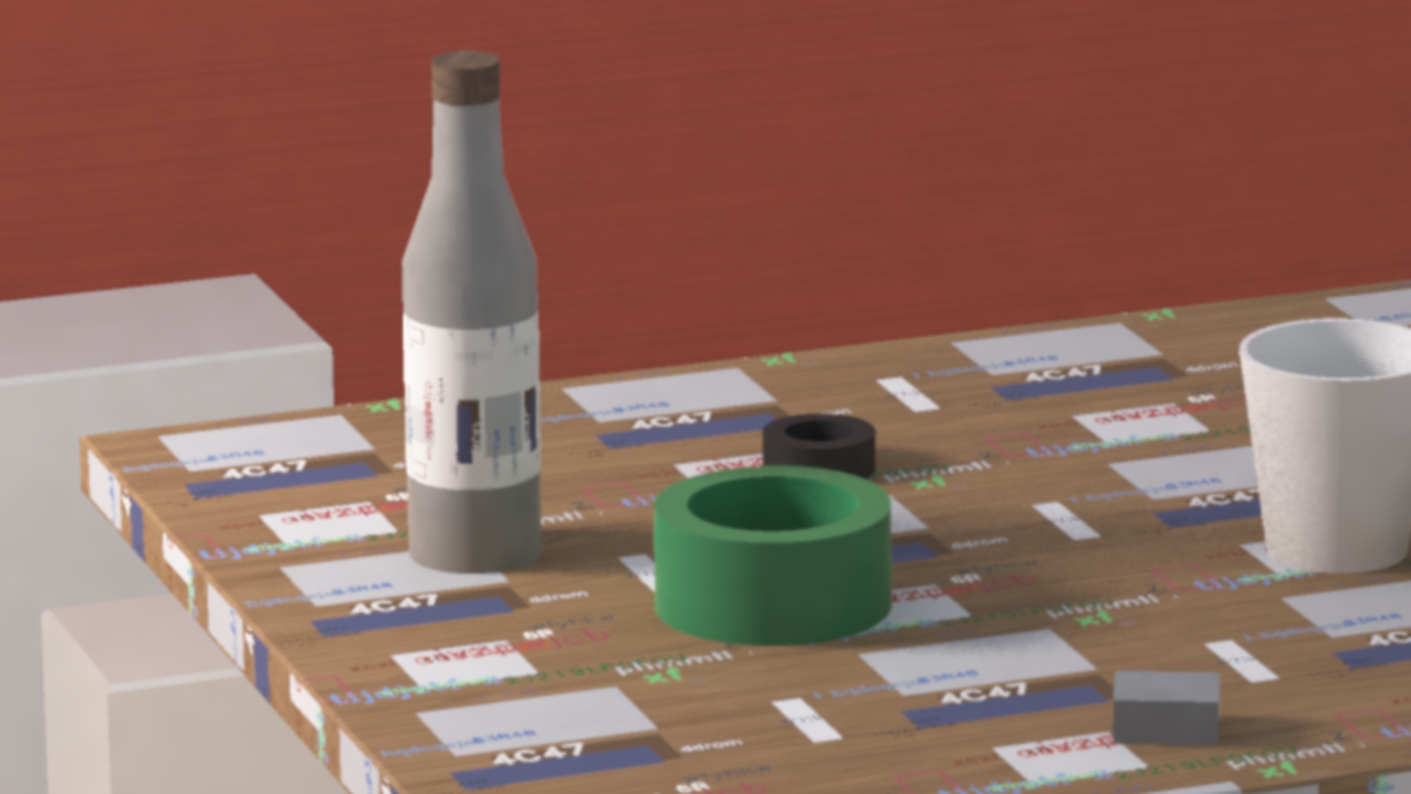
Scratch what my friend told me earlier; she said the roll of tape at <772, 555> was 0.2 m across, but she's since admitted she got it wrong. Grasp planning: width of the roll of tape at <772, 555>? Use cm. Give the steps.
Distance from the camera ≈ 333.1 cm
Edges: (655, 555), (891, 555)
Size in pixels = 891 − 655 = 236 px
Focal length ≈ 7580 px
Real size = distance from the camera × size in pixels / focal length = 333.1 × 236 / 7580 = 10.4 cm
